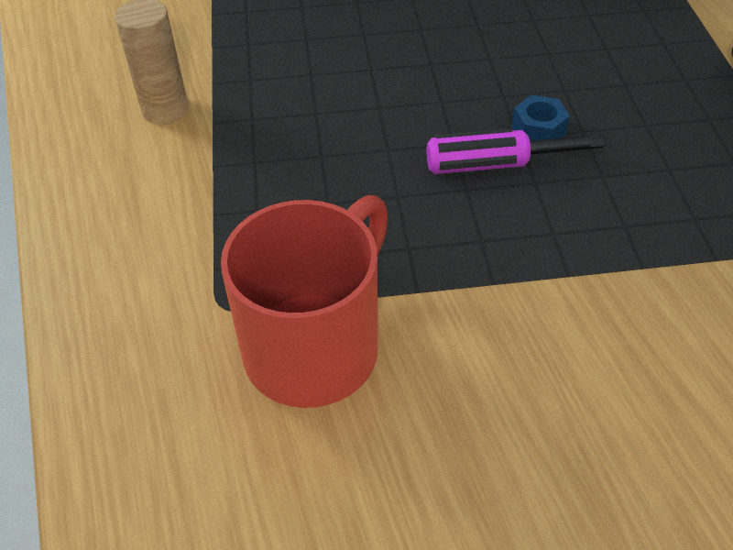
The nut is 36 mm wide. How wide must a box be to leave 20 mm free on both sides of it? 76 mm
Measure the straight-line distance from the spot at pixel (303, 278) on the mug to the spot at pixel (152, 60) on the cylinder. 191 mm
